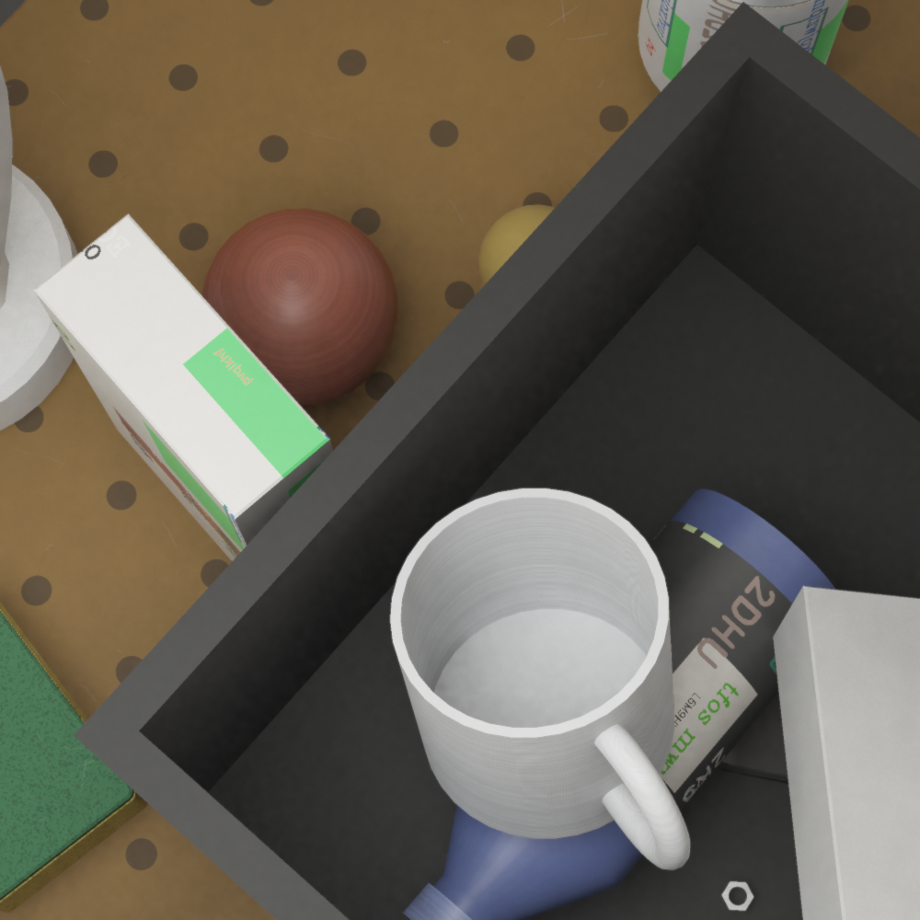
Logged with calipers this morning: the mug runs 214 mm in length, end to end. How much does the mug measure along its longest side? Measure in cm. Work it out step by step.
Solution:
True size ≈ 21.4 cm (as stated)
Answer: 21.4 cm
